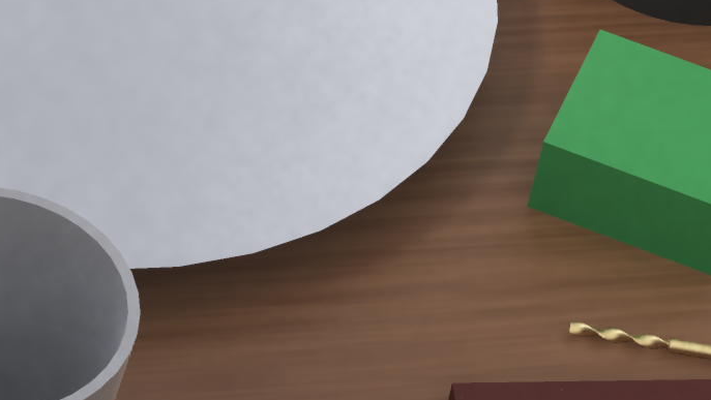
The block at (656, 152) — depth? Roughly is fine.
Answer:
It's about 1.11 m away.
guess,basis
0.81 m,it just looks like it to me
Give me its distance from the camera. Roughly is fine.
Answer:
Estimated at 1.11 m.
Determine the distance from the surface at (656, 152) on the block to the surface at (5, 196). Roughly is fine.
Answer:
Around 0.22 m, point to point.
